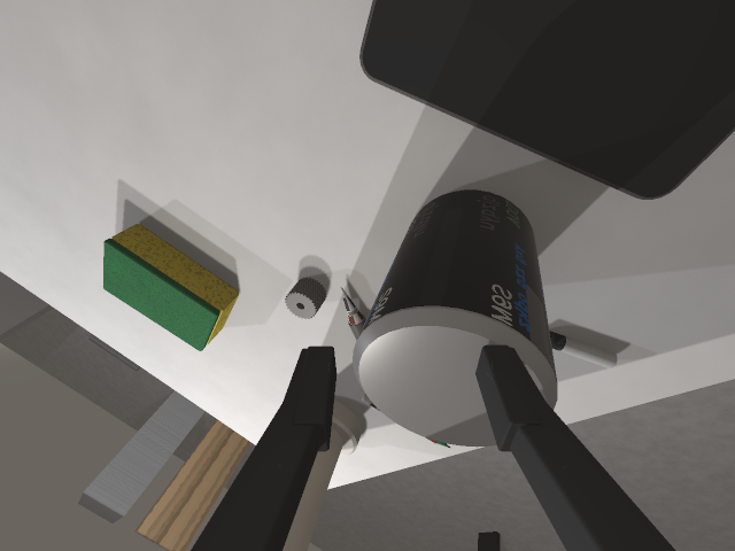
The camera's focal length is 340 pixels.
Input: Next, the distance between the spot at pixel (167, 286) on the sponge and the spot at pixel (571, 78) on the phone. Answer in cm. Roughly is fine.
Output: ~30 cm
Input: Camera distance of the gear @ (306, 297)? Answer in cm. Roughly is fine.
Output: ~25 cm
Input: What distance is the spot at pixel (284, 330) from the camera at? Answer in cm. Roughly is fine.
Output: ~31 cm
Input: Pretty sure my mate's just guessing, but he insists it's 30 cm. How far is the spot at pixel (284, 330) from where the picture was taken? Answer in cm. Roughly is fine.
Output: ~31 cm
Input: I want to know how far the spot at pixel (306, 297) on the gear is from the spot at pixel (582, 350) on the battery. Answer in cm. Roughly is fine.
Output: ~19 cm
